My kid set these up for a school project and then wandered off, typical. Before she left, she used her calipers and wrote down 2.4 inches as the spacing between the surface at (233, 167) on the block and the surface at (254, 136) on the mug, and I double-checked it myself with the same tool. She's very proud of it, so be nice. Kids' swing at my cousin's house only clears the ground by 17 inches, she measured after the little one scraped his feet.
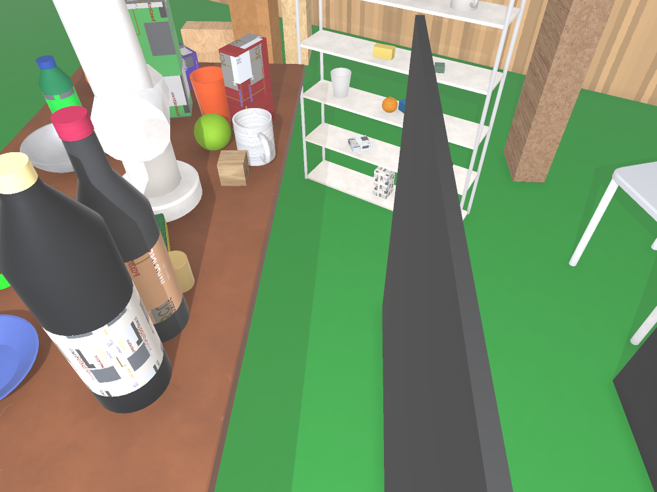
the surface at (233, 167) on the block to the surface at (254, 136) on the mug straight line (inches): 2.4
